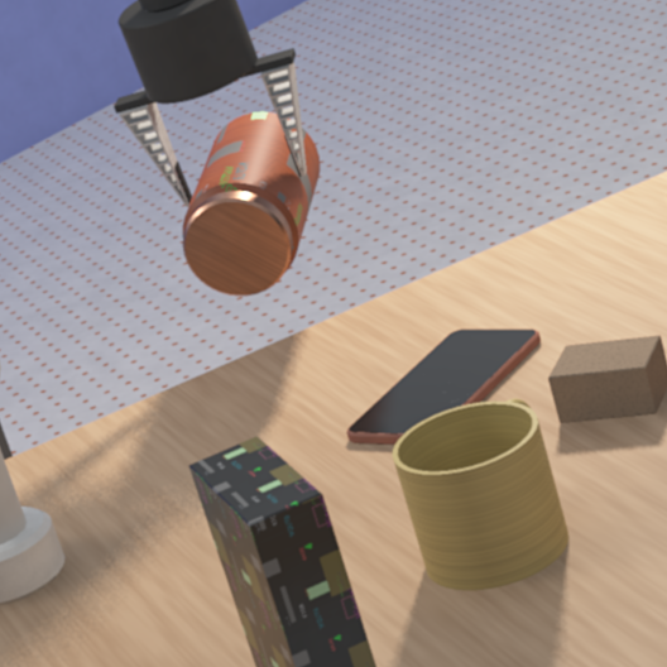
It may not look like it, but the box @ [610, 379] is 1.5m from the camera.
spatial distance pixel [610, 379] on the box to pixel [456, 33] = 4.031m
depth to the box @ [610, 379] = 1.5m
